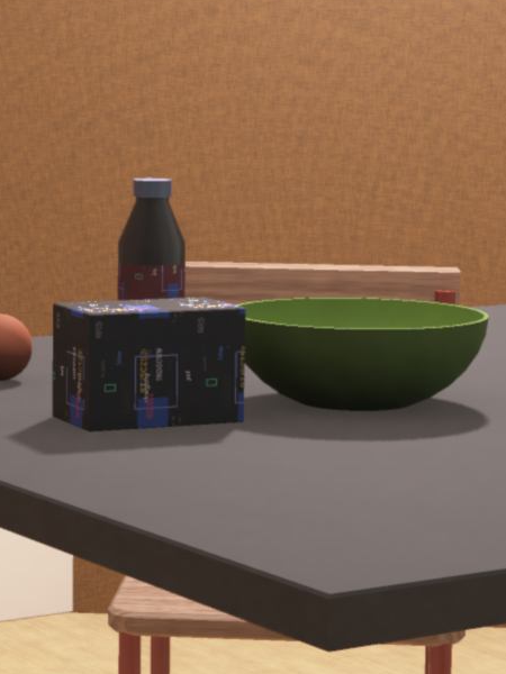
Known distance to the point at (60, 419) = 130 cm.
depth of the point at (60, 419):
130 cm
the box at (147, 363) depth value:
127 cm
